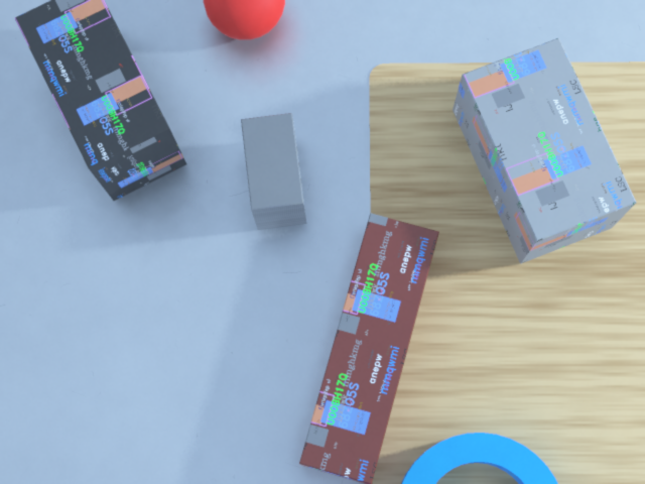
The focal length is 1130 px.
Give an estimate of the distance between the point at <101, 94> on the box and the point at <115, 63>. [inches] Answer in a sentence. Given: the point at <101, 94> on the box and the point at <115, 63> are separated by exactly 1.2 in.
Taking depth into account, the point at <101, 94> on the box and the point at <115, 63> are 1.2 in apart.
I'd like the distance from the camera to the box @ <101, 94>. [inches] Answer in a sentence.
The distance between the lens and the box @ <101, 94> is 38.3 in.
